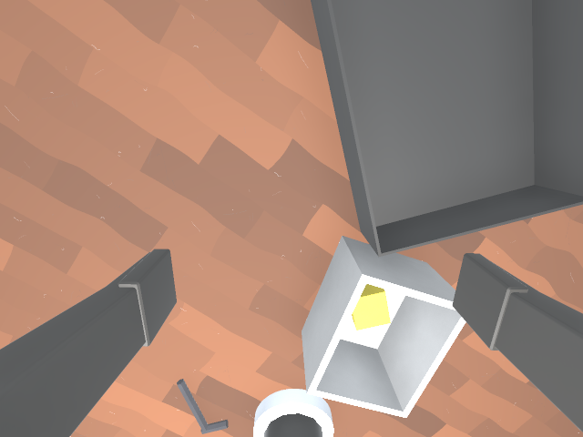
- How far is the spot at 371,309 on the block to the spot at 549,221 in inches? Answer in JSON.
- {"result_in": 7.3}
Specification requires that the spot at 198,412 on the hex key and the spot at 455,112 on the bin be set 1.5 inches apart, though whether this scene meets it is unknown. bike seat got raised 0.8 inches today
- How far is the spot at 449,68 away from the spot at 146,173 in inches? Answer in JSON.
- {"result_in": 10.3}
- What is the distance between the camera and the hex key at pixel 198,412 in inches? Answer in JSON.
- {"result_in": 12.8}
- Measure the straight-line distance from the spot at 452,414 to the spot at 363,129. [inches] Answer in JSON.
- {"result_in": 13.8}
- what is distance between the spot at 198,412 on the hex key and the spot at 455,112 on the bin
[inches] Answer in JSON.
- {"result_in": 15.7}
